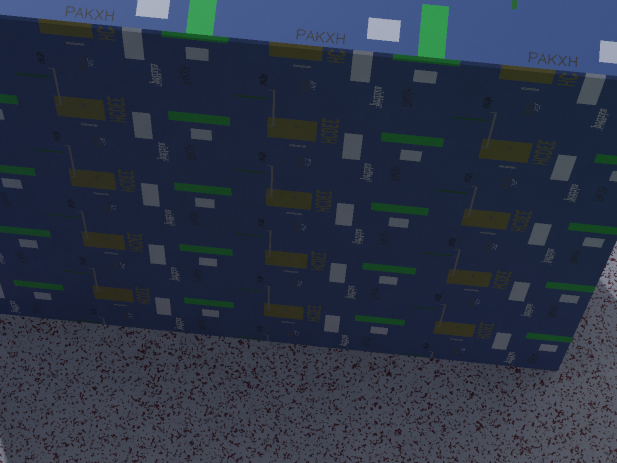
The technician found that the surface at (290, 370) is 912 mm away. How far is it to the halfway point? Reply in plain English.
It works out to 456 mm.
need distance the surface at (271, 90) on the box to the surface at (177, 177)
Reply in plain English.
84 mm
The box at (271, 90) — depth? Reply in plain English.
675 mm.
